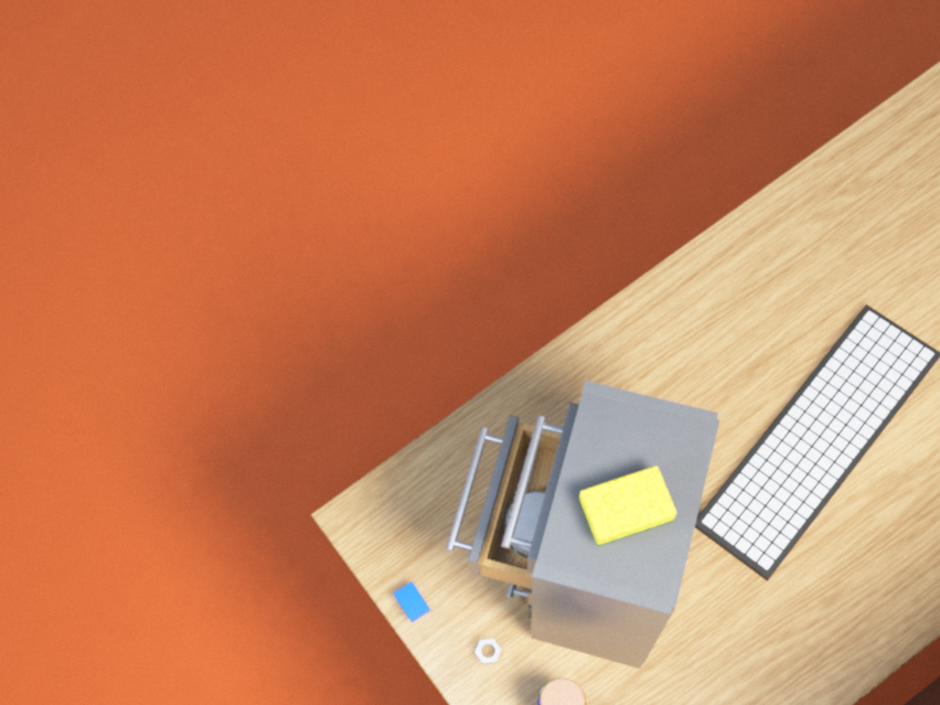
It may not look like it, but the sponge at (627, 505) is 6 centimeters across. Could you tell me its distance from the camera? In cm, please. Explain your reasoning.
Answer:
Actual size ≈ 6.0 cm (as stated)
Edges: (618, 479), (636, 533)
Size in the image = √((636 - 618)² + (533 - 479)²) = 57 px
Focal length ≈ 1290 px
Distance = focal length · actual size / size in the image = 1290 · 6.0 / 57 = 135.8 cm
